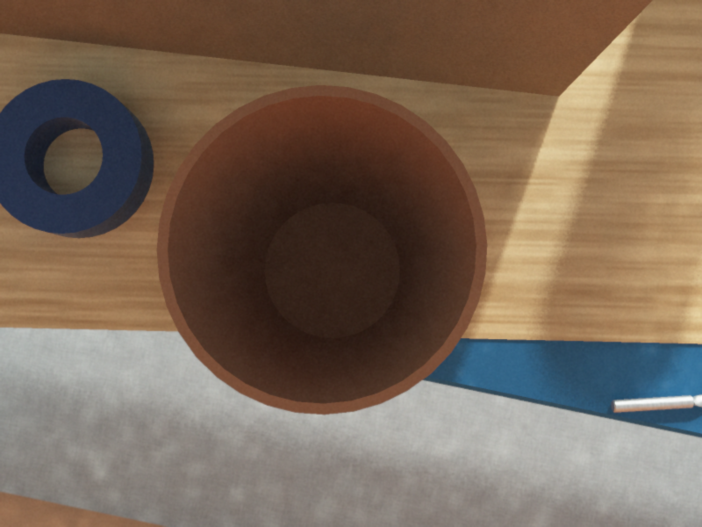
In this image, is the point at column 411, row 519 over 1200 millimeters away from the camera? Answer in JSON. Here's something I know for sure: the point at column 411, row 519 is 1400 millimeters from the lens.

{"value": true}

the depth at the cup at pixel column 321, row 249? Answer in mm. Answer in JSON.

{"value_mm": 435}

